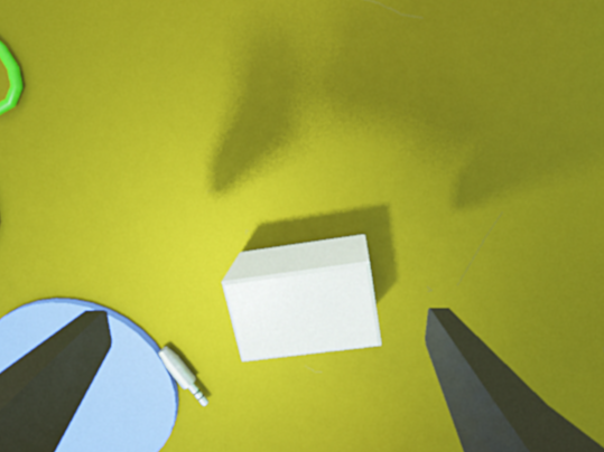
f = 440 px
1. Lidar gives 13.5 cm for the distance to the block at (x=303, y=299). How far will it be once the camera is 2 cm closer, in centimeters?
11.5 cm.
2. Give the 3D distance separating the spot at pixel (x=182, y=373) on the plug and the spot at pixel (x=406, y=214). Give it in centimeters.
10.5 cm.
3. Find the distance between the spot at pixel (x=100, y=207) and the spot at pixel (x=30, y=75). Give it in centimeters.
4.8 cm.
